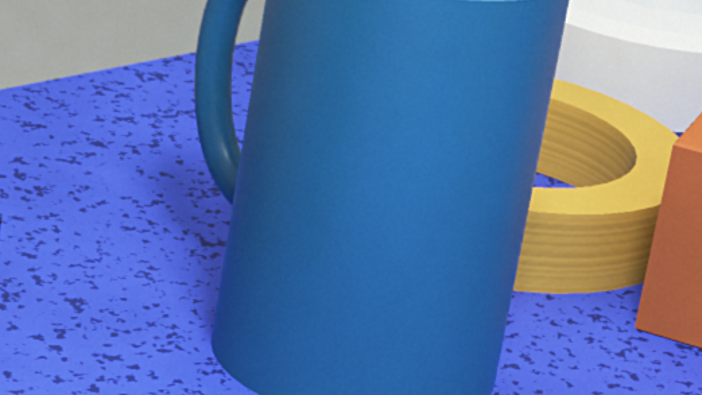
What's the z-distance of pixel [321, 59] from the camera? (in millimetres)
781 mm
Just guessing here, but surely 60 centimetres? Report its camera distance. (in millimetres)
781 mm
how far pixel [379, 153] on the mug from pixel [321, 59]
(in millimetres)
26 mm
